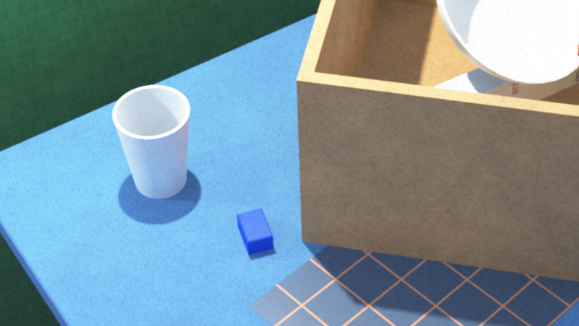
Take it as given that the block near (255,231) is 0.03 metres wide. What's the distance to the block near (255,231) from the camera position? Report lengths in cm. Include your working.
Real size ≈ 3.0 cm (your figure)
Endpoints: (241, 236), (267, 226)
Apparent size = √((267 - 241)² + (236 - 226)²) = 28 px
Focal length ≈ 1310 px
Depth = focal length · real size / apparent size = 1310 · 3.0 / 28 = 140.4 cm
